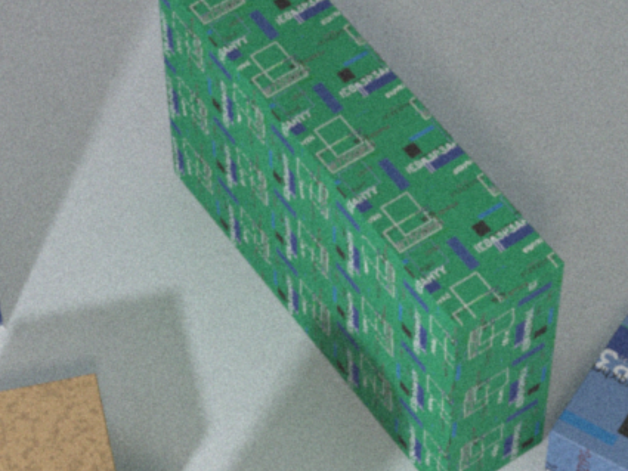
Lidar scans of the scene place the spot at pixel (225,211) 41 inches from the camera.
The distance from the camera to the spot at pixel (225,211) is 41 inches.
